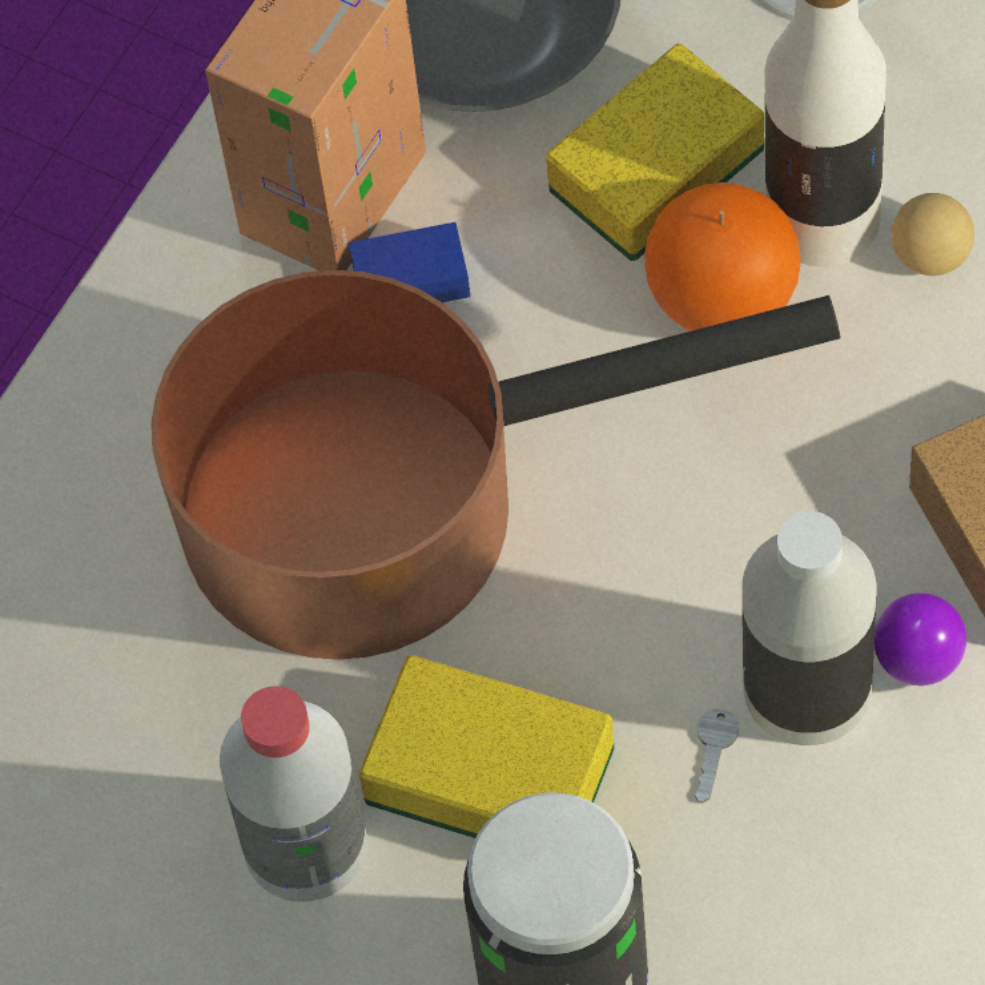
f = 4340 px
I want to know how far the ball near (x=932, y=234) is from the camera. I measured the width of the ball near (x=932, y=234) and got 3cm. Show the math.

True span = 3.0 cm (as stated)
Opposite edges: (892, 234), (973, 234)
Apparent span = 973 − 892 = 81 px
Distance = focal length × true span / apparent span = 4340 × 3.0 / 81 = 160.7 cm
